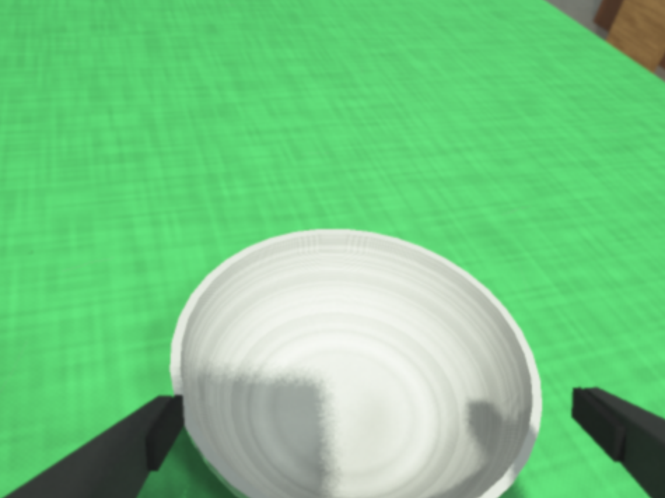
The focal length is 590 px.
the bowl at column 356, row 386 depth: 230 millimeters
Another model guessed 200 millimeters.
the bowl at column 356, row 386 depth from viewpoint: 230 millimeters
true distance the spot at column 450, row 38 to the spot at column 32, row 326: 423 millimeters
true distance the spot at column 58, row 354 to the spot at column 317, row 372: 101 millimeters
